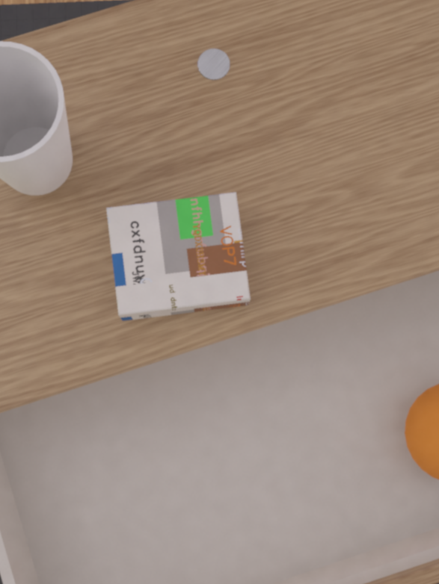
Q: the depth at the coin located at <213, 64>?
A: about 66.4 centimetres
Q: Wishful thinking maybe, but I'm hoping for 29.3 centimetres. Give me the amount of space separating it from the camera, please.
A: about 66.4 centimetres
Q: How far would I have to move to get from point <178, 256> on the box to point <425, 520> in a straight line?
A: about 29.6 centimetres
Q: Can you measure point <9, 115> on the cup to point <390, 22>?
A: about 27.5 centimetres
